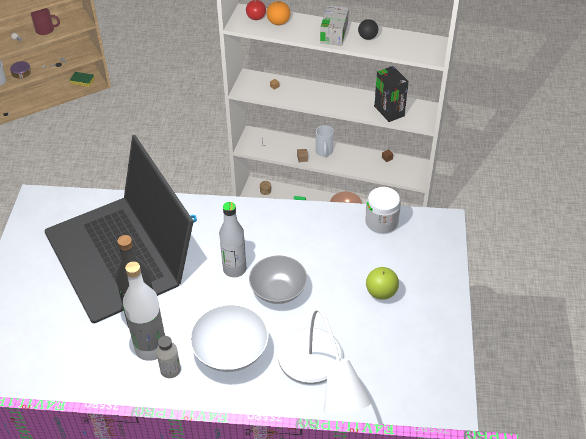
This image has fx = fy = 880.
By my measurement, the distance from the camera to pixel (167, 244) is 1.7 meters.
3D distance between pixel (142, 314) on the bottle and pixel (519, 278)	1.44 meters
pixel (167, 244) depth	1.7 meters
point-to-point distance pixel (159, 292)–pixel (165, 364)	0.19 meters
